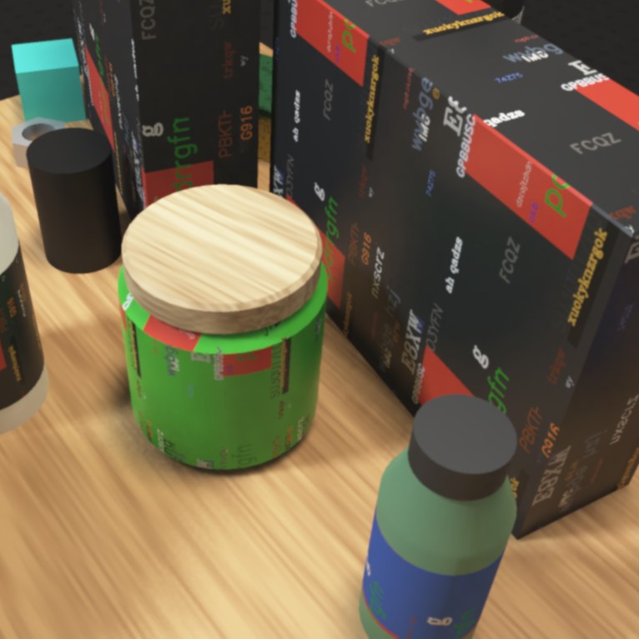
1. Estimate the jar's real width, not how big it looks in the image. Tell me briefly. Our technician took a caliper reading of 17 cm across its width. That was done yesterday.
17 cm
